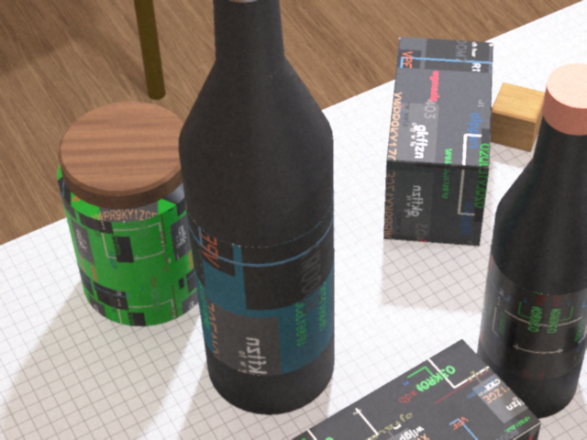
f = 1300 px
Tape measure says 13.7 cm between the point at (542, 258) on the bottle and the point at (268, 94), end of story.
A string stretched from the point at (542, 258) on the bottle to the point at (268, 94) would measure 13.7 cm.
